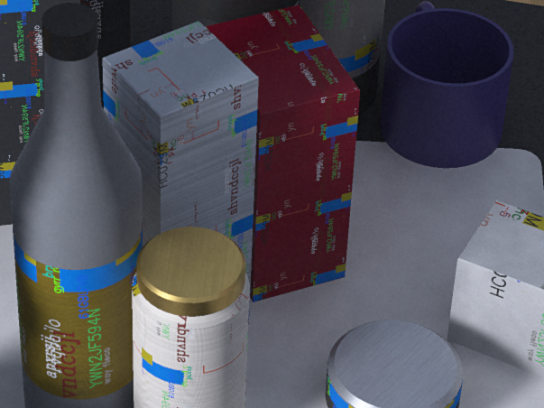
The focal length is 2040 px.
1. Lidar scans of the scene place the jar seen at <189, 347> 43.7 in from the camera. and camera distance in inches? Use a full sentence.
The distance between the lens and the jar seen at <189, 347> is 43.7 in.
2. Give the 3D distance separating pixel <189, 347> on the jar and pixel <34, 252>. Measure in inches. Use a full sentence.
The vector from pixel <189, 347> on the jar to pixel <34, 252> has a length of 3.9 in.
